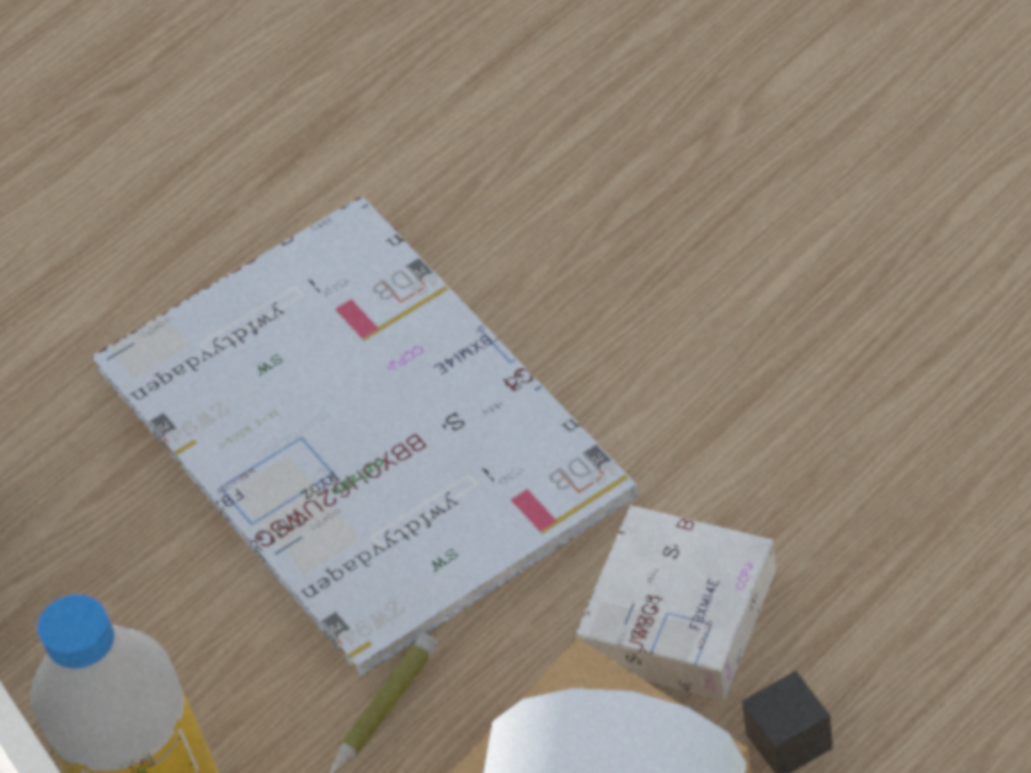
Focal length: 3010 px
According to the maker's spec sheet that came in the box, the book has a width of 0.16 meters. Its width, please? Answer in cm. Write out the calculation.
True size ≈ 16.0 cm (given)
There's nothing to calculate: the width is 16.0 cm.
